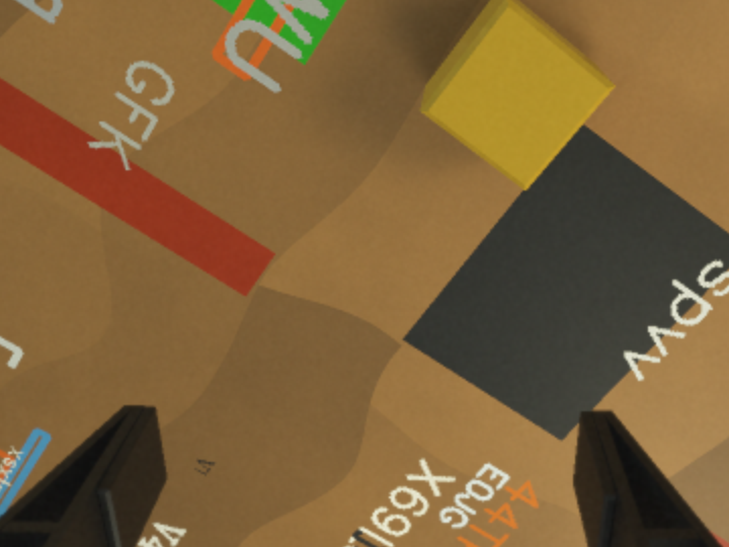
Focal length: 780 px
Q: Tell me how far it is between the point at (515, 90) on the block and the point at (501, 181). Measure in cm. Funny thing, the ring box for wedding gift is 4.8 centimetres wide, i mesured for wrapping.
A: 4.8 centimetres
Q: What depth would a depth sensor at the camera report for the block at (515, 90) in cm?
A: 18.3 centimetres
